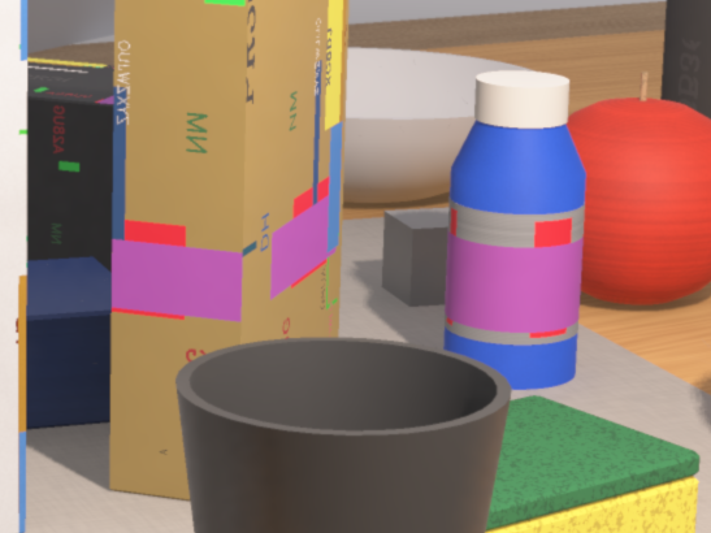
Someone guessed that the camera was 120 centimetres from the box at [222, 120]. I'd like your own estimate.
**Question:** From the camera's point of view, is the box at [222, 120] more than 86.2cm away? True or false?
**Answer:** false

